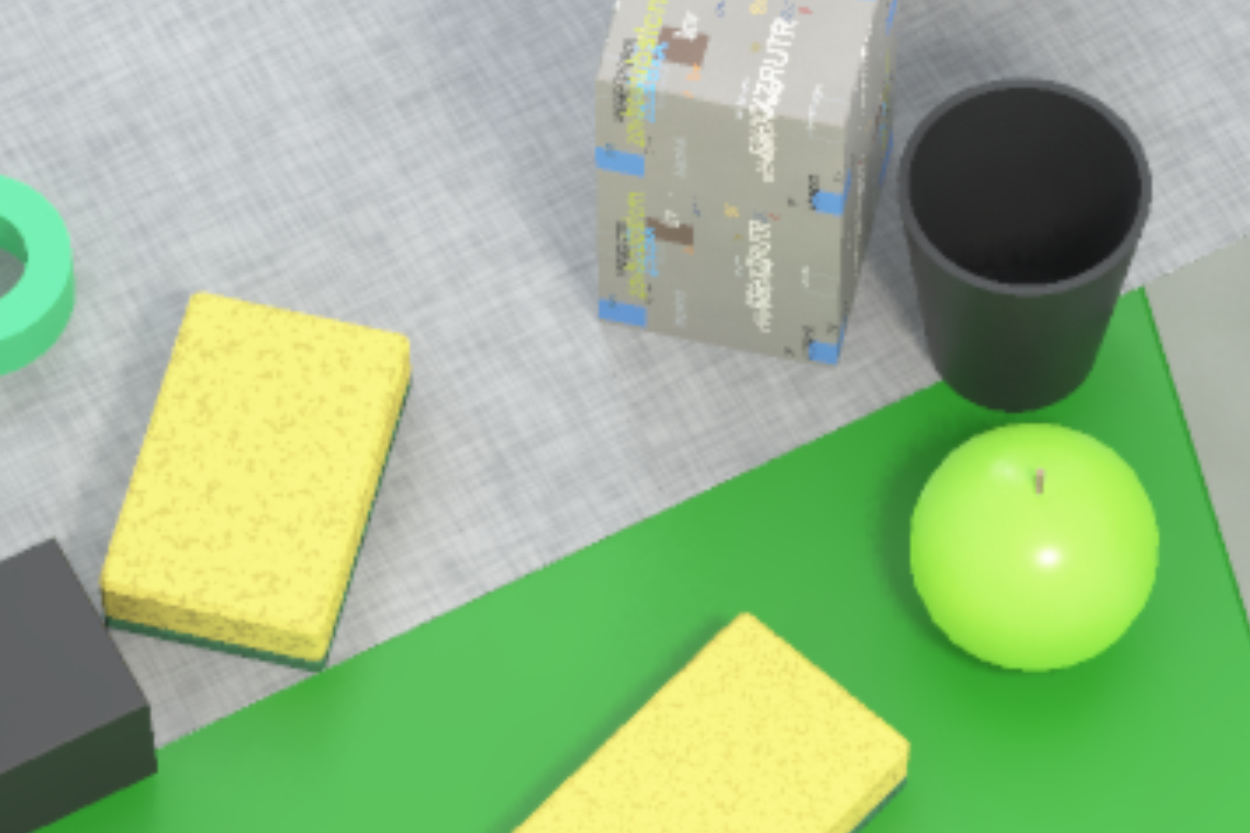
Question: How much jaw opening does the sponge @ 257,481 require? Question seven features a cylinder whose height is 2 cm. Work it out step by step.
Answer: Depth: about 197.6 cm
Edge pixels: (146, 447), (368, 514)
Span in pixels = sqrt((368 - 146)^2 + (514 - 447)^2) = 232 px
Focal length: about 7240 px
Physical span = depth * span in pixels / focal length = 197.6 * 232 / 7240 = 6.3 cm
